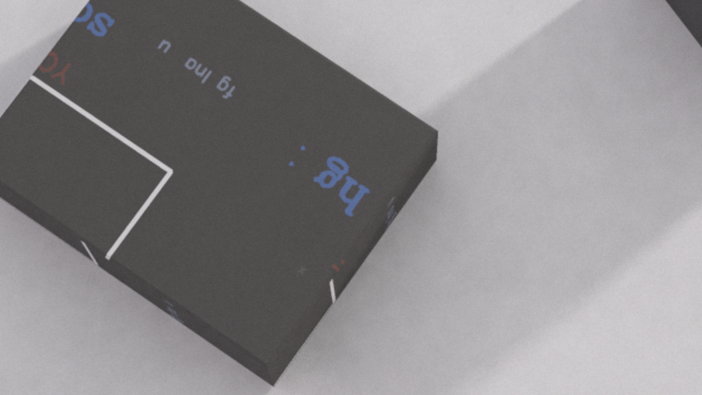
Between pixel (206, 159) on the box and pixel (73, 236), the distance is 36 millimeters.
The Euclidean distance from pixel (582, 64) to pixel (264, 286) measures 104 millimeters.
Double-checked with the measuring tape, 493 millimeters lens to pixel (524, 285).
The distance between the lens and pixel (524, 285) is 493 millimeters.
